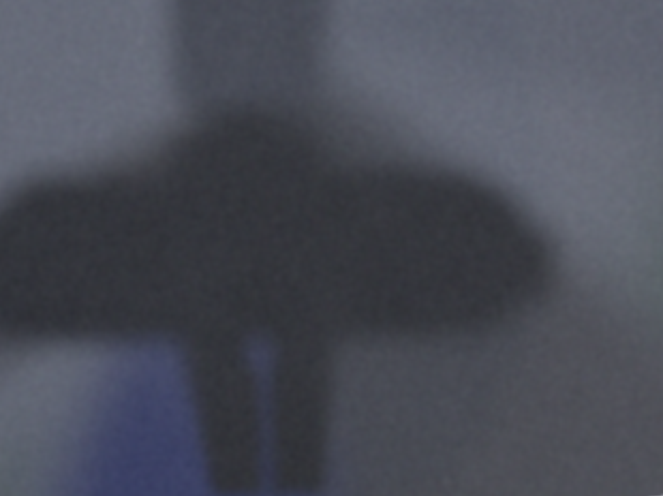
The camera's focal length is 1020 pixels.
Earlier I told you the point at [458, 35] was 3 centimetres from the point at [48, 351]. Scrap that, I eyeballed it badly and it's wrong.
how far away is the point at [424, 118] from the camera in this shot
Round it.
about 11 centimetres
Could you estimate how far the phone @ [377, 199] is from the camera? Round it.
about 11 centimetres
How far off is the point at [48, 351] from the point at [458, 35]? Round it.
about 5 centimetres
